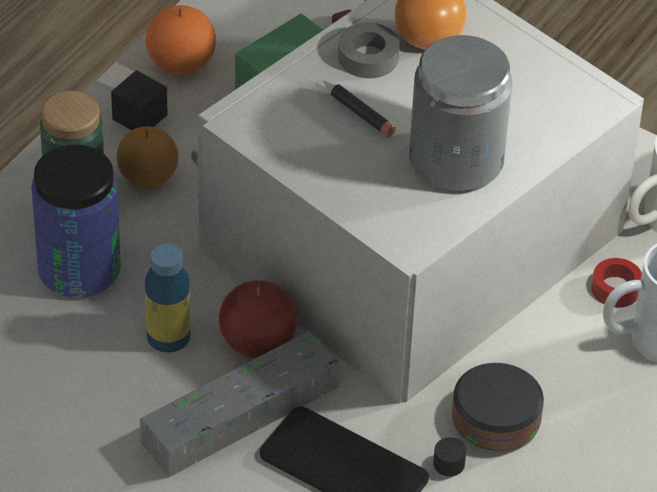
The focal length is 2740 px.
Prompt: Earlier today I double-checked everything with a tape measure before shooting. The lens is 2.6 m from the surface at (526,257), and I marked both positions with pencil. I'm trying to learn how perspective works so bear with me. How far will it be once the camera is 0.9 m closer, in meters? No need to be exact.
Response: Going by the figure you gave, it's 1.7 m.

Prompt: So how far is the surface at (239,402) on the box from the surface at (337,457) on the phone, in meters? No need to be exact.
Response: It comes to 0.1 m.

